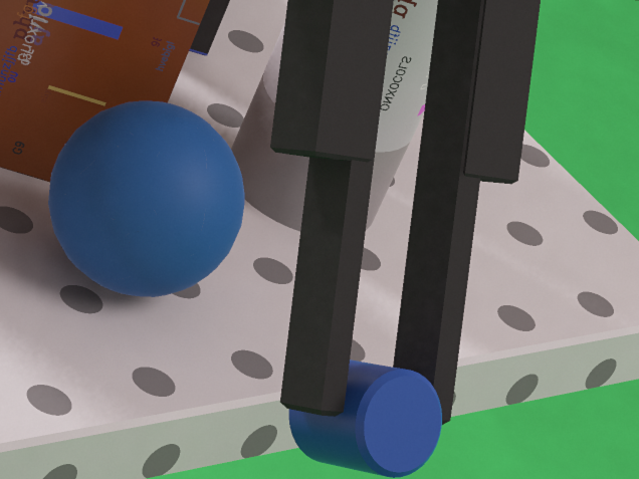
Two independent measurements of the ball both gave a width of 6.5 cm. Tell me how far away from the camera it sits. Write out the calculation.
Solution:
Actual size ≈ 6.5 cm (as stated)
Endpoints: (48, 199), (243, 199)
Size in the image = 243 − 48 = 195 px
Focal length ≈ 3120 px
Distance = focal length × actual size ÷ size in the image = 3120 × 6.5 ÷ 195 = 104.0 cm
